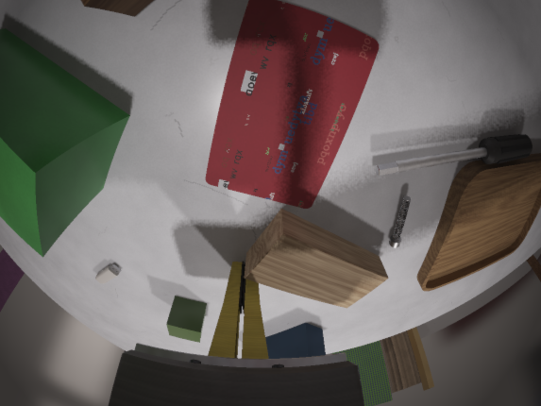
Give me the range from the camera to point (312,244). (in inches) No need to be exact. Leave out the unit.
4
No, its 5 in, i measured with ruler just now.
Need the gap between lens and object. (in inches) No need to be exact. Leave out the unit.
5
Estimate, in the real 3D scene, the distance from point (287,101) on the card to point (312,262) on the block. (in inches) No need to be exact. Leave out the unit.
4
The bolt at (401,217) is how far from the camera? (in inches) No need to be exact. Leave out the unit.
5
